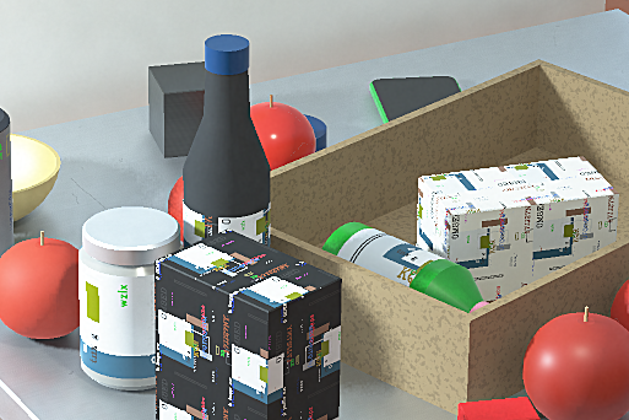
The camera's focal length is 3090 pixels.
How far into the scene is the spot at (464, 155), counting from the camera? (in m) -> 2.4 m
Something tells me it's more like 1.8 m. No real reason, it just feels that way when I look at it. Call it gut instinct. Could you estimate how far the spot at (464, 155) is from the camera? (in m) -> 2.4 m
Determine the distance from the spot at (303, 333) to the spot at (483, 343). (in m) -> 0.2 m
